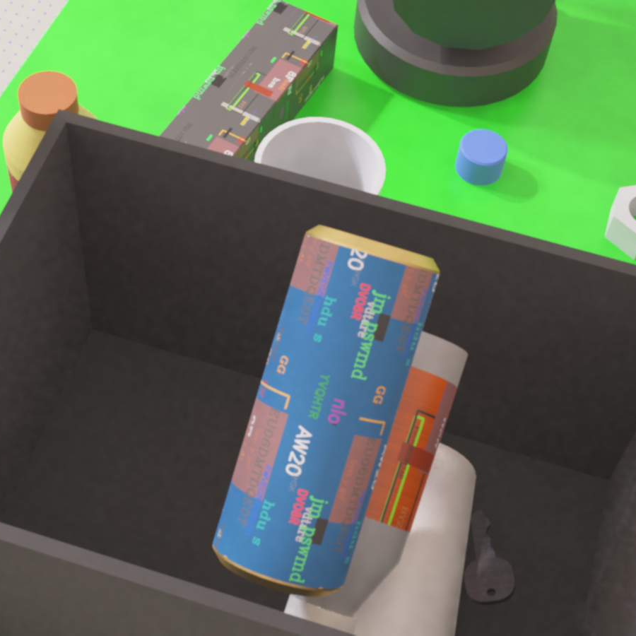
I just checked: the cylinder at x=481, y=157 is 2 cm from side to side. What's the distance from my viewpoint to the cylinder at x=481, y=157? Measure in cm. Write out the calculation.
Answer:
True span ≈ 2.0 cm, as given
Edge pixels: (458, 151), (504, 163)
Apparent span = sqrt((504 - 458)^2 + (163 - 151)^2) = 48 px
Focal length ≈ 1320 px
Depth = focal length * true span / apparent span = 1320 * 2.0 / 48 = 55.0 cm
